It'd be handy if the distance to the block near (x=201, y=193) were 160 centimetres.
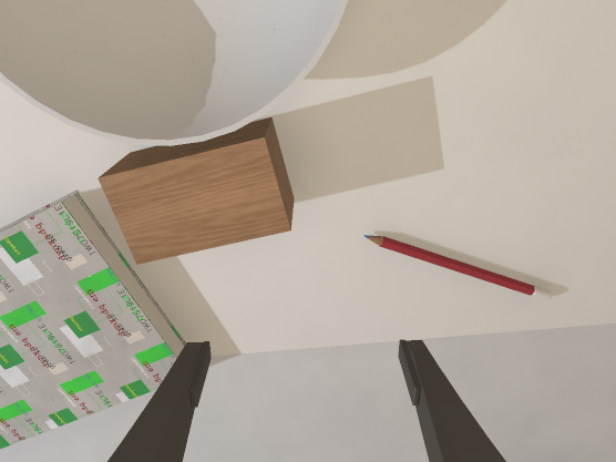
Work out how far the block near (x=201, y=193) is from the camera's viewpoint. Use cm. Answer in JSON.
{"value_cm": 25.5}
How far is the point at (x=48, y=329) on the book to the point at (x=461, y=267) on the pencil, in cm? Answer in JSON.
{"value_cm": 28.3}
